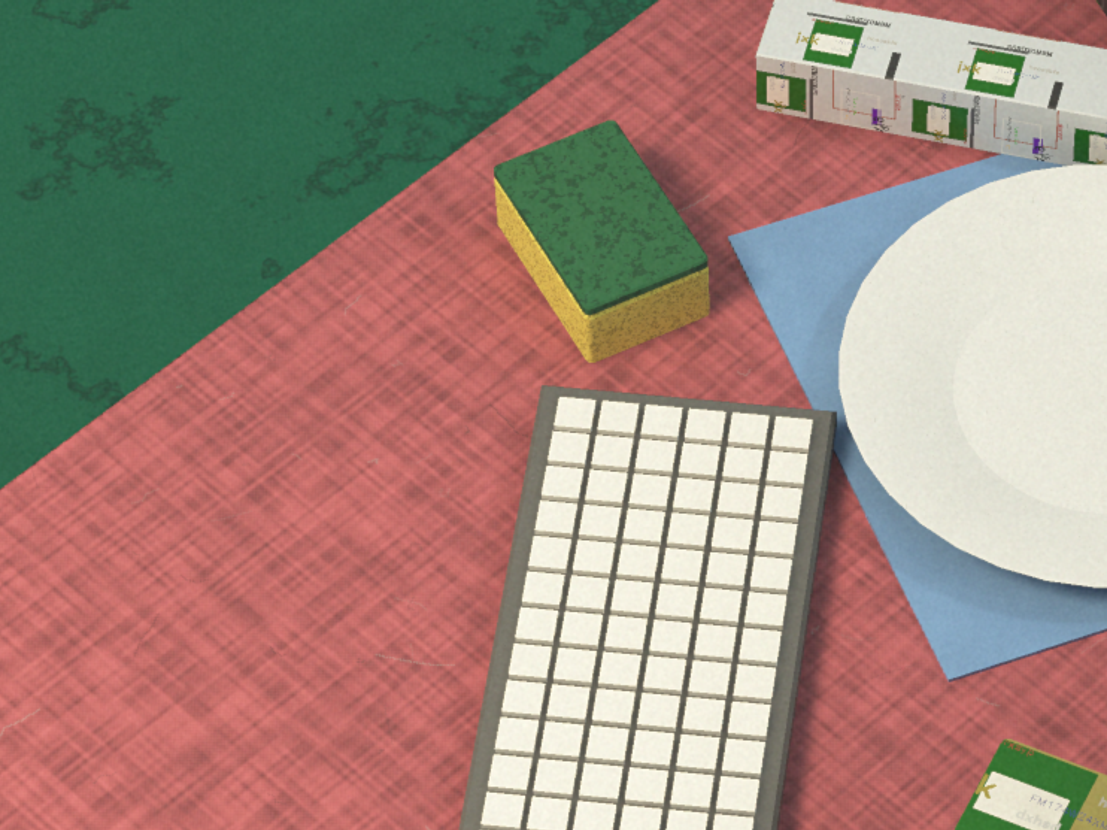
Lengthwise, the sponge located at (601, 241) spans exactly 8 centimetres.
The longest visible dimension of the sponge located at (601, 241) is 8 centimetres.
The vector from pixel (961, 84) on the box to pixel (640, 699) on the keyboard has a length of 28 centimetres.
